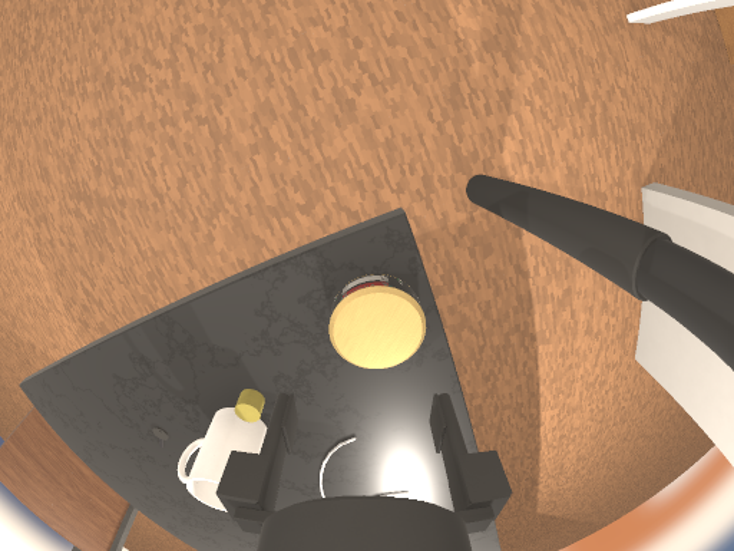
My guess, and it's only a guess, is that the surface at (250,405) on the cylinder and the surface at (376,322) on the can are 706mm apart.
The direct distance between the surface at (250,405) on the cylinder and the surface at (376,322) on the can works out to 176mm.
